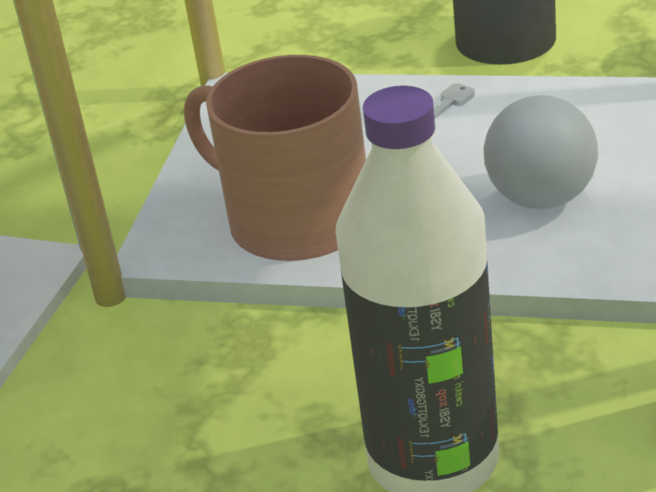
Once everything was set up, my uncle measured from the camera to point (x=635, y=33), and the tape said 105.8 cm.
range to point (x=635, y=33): 105.8 cm
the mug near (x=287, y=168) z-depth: 82.5 cm
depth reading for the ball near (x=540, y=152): 83.2 cm
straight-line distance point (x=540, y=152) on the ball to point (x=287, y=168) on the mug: 14.3 cm
